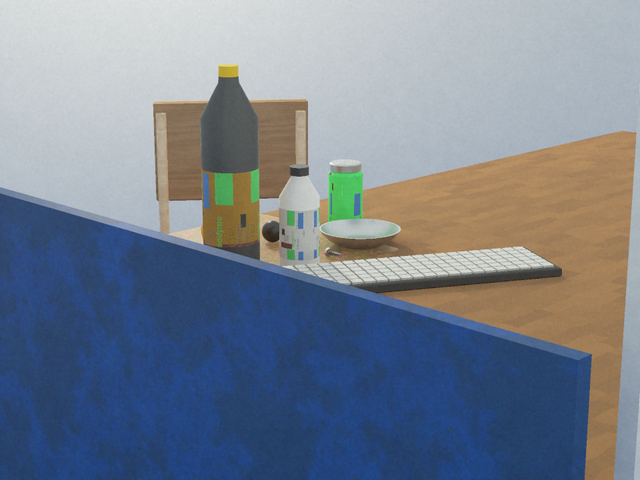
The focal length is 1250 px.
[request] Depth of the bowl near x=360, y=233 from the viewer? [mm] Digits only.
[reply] 2117
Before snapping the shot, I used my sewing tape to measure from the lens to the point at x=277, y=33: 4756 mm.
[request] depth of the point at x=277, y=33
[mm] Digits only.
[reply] 4756
